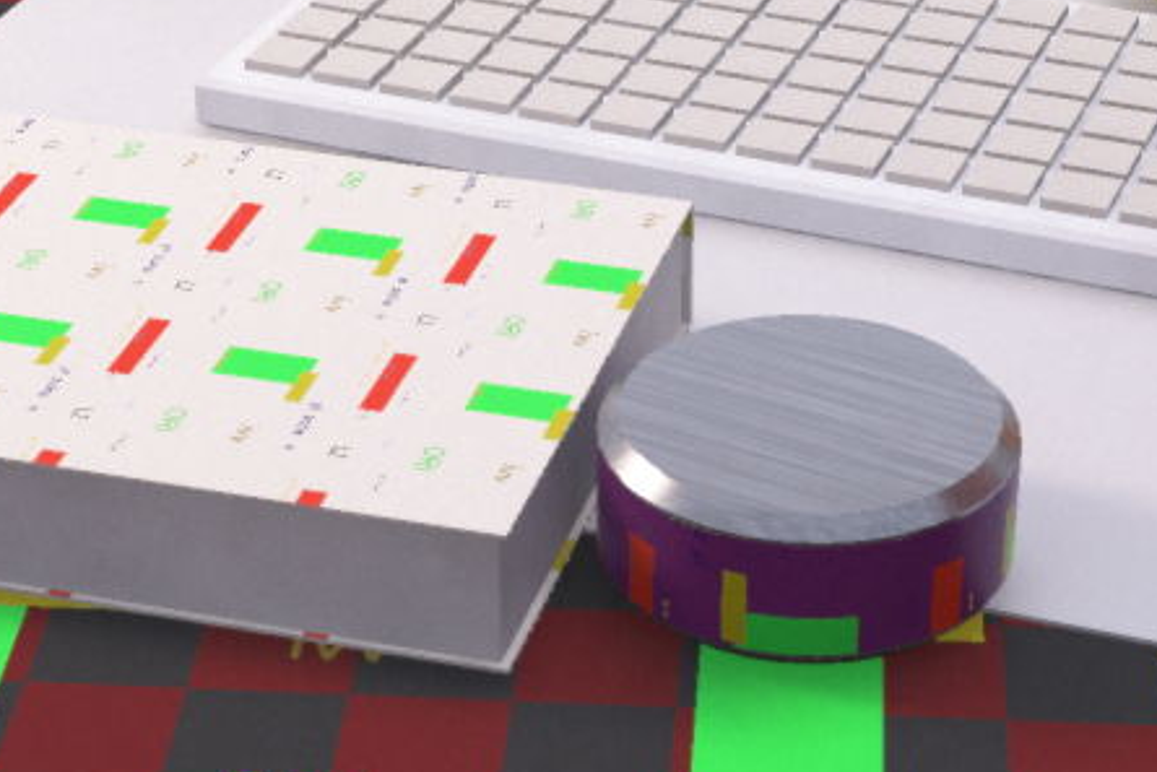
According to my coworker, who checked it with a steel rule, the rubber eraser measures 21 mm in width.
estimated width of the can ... 83 mm.
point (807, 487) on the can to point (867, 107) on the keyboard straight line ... 206 mm.
